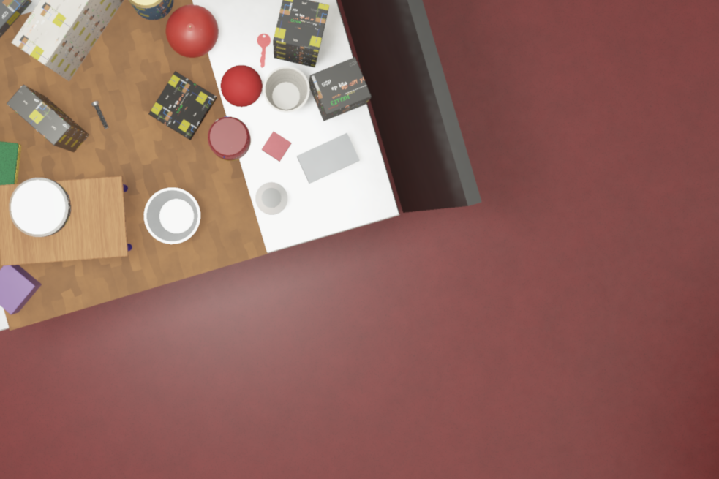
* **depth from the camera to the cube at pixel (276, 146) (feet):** 6.6
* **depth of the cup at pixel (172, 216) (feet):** 6.7
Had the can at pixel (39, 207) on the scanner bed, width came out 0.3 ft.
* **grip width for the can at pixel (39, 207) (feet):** 0.3
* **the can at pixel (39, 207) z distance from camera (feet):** 6.2
